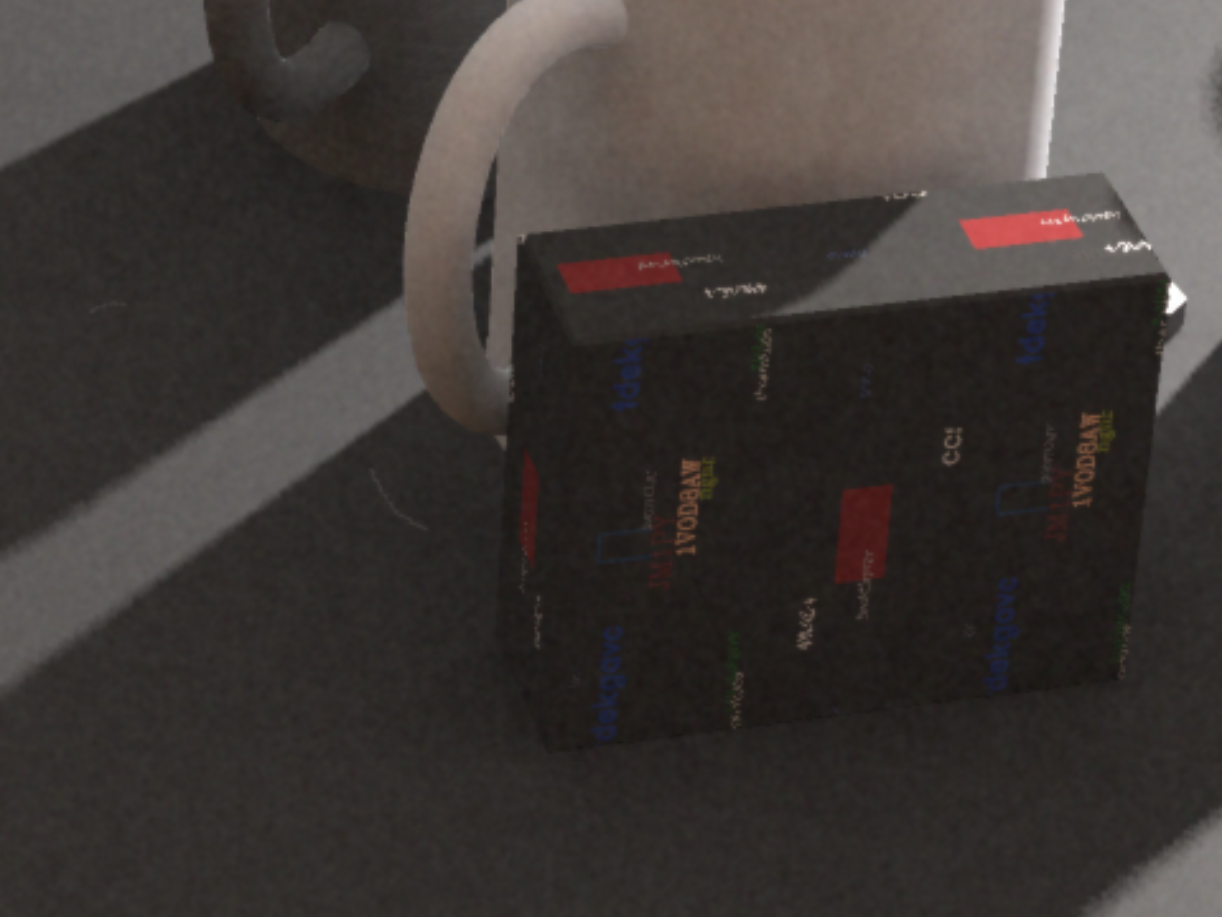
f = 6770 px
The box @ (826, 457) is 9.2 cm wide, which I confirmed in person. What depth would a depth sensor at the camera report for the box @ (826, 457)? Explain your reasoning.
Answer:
Real size = 9.2 cm, as given
Edges: (505, 496), (1150, 427)
Apparent size = √((1150 - 505)² + (496 - 427)²) = 649 px
Depth = focal length × real size / apparent size = 6770 × 9.2 / 649 = 96.0 cm
